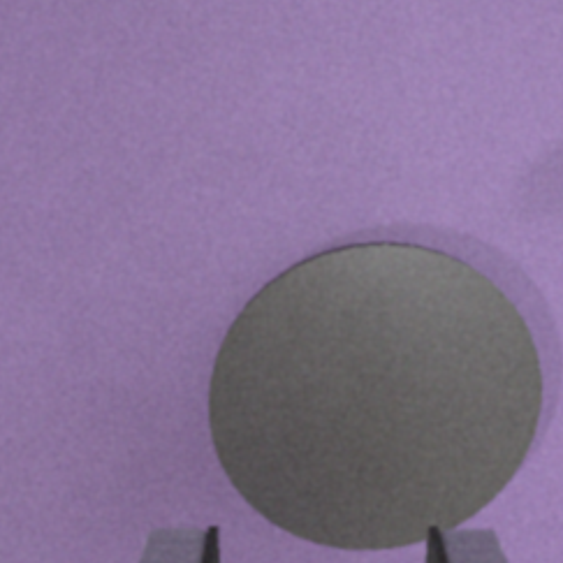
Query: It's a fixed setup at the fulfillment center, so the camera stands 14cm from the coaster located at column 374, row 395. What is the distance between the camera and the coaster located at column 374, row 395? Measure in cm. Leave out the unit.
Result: 14
